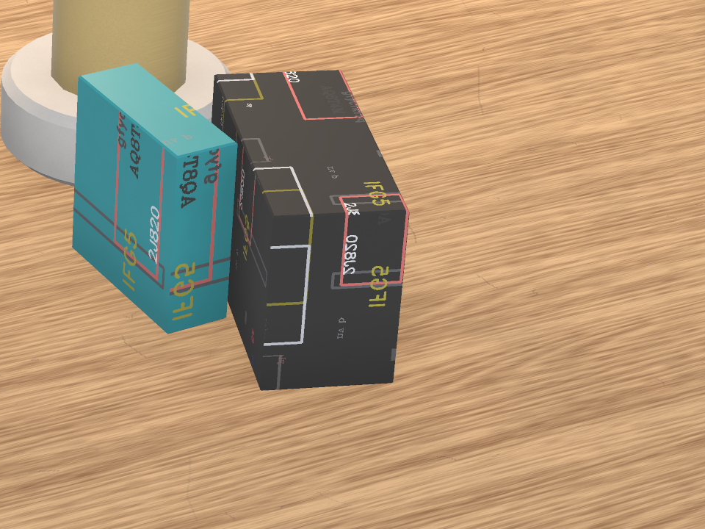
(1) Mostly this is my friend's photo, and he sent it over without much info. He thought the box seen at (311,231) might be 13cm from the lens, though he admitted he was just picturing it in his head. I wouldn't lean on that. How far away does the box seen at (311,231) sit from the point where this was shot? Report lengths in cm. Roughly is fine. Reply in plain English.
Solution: About 127cm from the camera.
